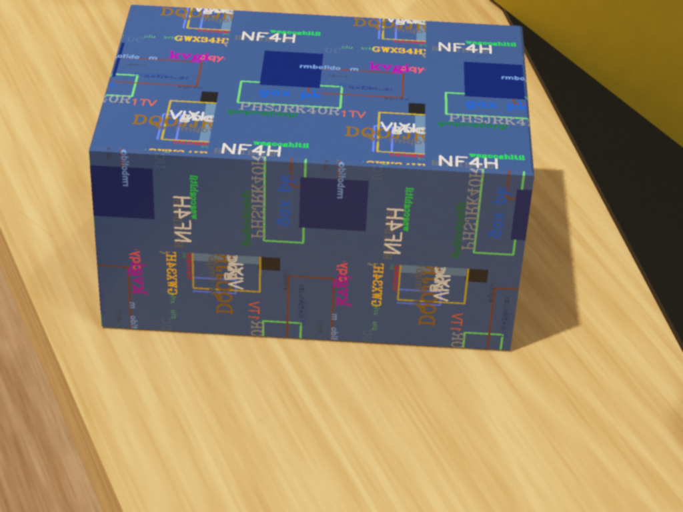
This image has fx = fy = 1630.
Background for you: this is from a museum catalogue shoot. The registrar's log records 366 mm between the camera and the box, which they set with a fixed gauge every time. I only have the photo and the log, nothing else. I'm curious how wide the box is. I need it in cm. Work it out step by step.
Depth ≈ 36.6 cm, as given
Edge pixels: (89, 164), (532, 189)
Size in pixels = sqrt((532 - 89)^2 + (189 - 164)^2) = 444 px
Physical size = depth * size in pixels / focal length = 36.6 * 444 / 1630 = 10.0 cm
